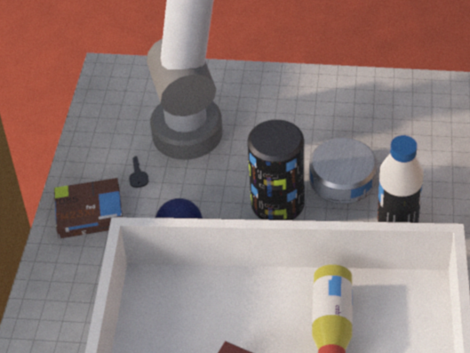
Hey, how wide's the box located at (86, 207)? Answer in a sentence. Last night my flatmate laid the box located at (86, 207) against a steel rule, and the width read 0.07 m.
For the box located at (86, 207), the width is 0.07 m.

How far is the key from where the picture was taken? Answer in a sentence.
The key sits 1.29 m from the camera.

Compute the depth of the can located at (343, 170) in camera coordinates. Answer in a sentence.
The range from the camera to the can located at (343, 170) is 1.26 m.

